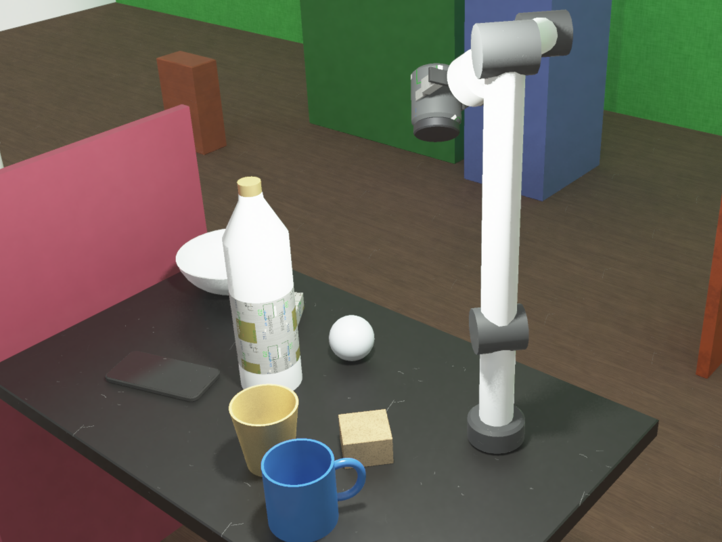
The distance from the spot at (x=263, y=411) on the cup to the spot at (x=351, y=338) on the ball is 200 mm.
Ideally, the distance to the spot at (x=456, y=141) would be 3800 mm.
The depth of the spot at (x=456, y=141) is 3584 mm.
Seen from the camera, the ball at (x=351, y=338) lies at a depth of 1384 mm.
